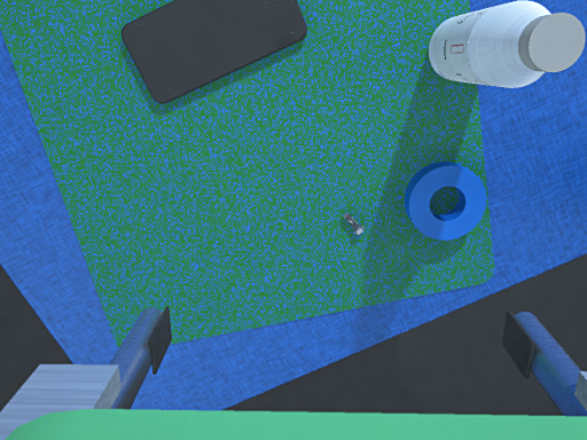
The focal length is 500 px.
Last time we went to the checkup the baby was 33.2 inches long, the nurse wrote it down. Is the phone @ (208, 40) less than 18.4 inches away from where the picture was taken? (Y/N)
Y

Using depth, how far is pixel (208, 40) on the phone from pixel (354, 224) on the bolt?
7.9 inches

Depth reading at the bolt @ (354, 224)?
18 inches

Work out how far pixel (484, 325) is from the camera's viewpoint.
59.6 inches

